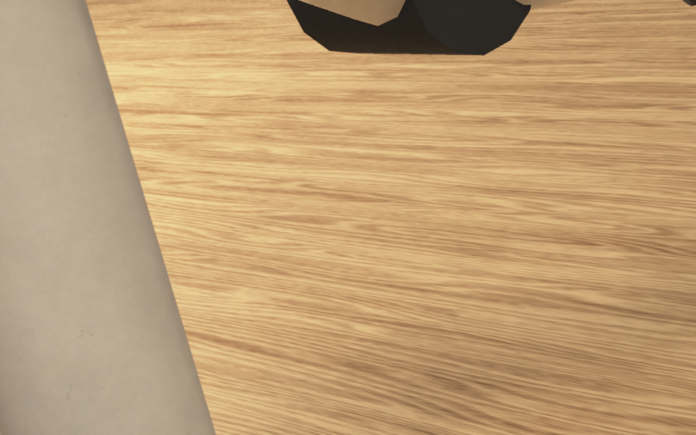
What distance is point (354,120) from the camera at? 59 in
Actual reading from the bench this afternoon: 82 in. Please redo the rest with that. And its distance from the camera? 82 in
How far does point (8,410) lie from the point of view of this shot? 23.1 in
